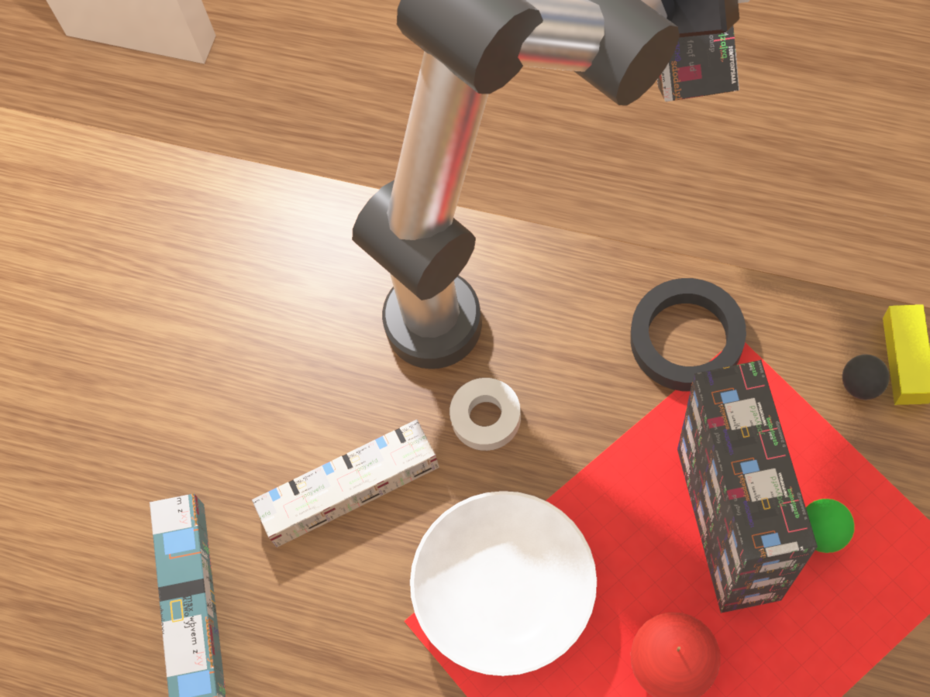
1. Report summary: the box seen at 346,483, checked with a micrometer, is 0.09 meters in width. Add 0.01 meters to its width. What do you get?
0.1 meters
